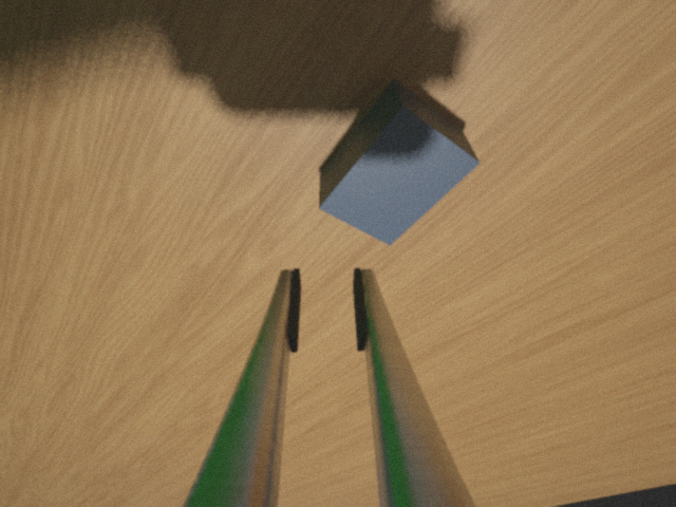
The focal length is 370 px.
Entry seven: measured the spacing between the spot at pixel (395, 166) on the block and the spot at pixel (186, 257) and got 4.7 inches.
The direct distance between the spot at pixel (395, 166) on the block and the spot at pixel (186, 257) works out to 4.7 inches.
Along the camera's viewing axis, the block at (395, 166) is 4.9 inches out.
